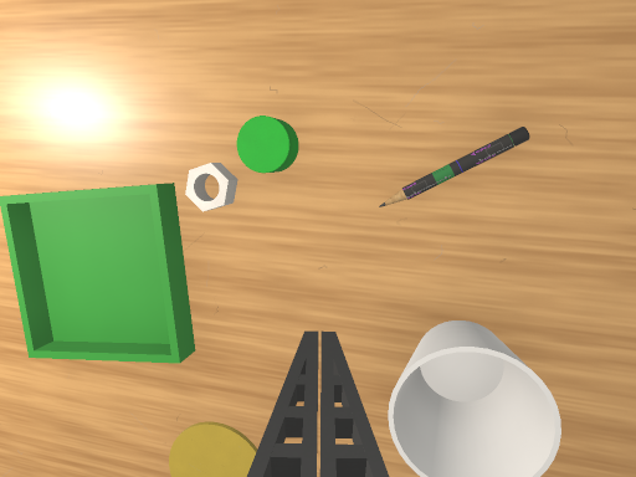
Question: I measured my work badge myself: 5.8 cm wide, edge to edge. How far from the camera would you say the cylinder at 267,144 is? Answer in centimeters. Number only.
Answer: 30.2

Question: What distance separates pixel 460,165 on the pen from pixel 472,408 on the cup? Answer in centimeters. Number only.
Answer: 17

